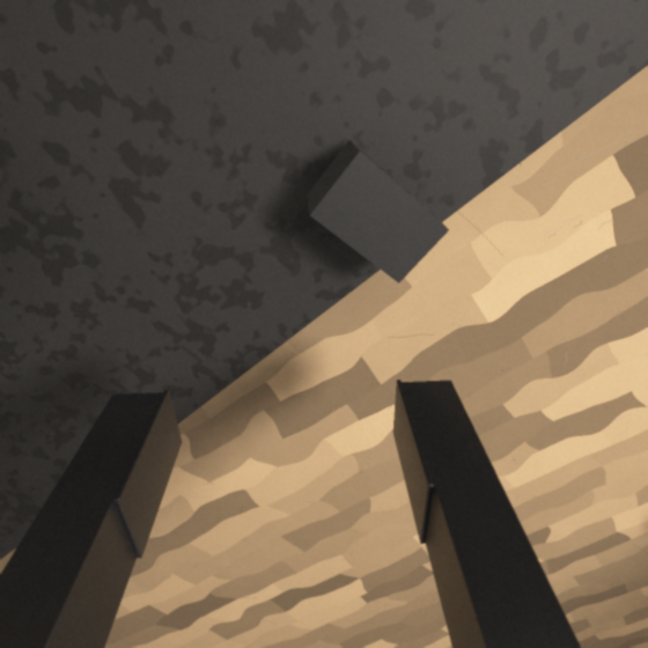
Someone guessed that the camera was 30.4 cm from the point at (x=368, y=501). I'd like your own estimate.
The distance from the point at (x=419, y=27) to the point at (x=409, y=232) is 5.8 cm.
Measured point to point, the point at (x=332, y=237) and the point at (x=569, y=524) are 23.1 cm apart.
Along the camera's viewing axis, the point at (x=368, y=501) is 23.1 cm out.
